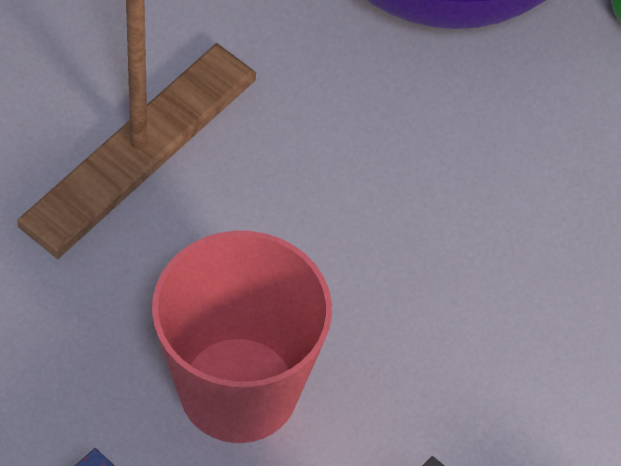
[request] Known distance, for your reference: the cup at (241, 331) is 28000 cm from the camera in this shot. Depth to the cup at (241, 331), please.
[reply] It looks closer to 129 cm, so I'd double-check that 28000 cm.
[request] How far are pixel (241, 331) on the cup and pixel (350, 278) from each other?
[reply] Estimated: 7 cm.
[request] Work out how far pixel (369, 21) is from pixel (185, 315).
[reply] roughly 25 cm
